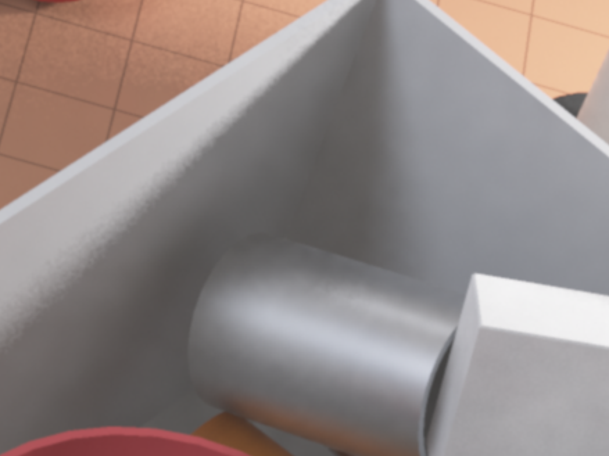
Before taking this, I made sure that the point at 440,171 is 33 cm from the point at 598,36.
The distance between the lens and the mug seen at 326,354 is 115.7 cm.
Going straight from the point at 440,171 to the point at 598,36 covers 33 cm.
